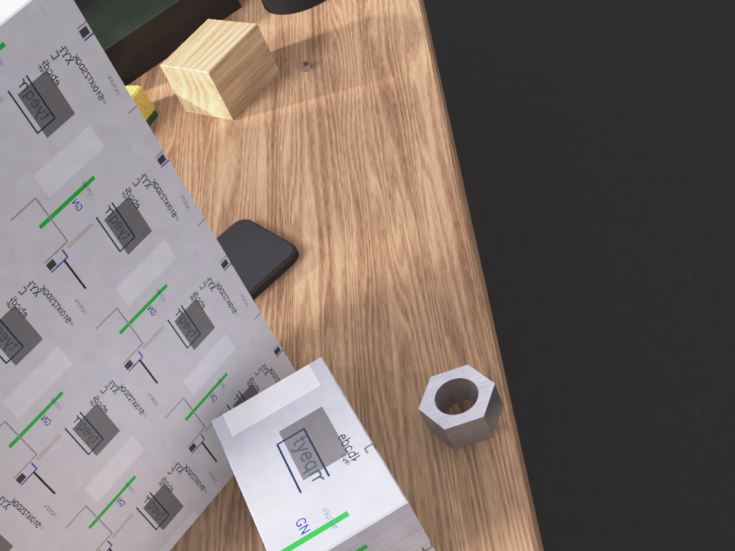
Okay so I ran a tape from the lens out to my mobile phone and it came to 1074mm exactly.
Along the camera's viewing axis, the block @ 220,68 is 842mm out.
